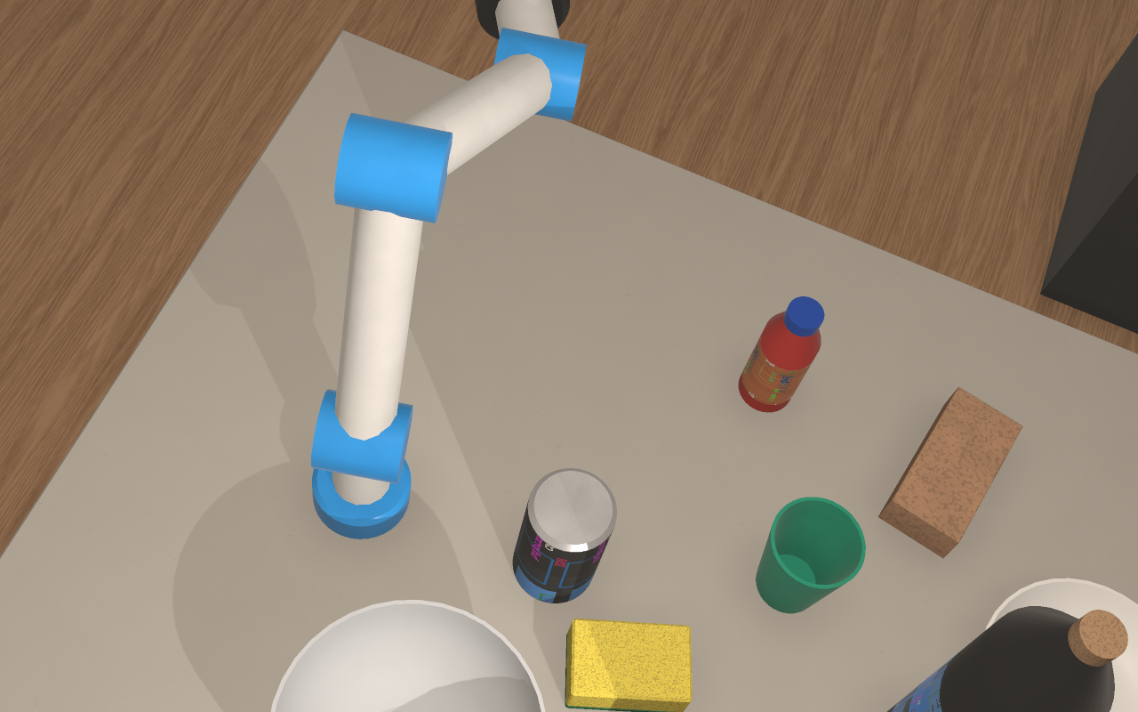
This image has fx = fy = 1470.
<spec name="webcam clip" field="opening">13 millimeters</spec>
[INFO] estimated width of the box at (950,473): 65 millimeters
